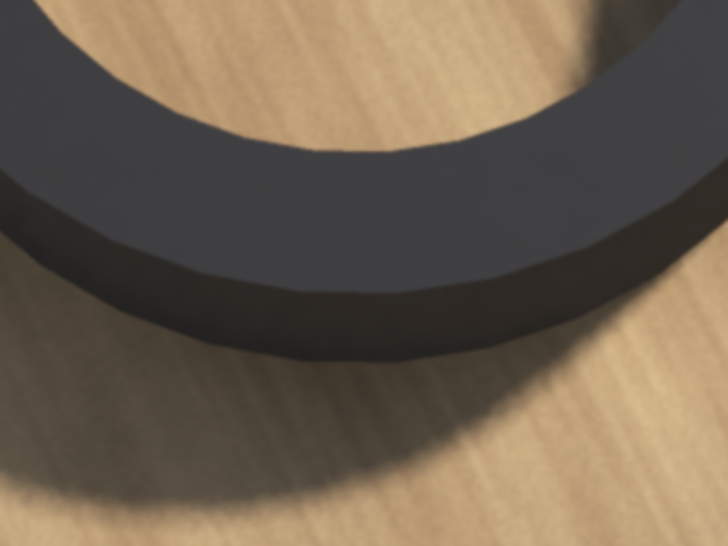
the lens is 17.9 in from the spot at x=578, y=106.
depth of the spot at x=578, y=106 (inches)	17.9
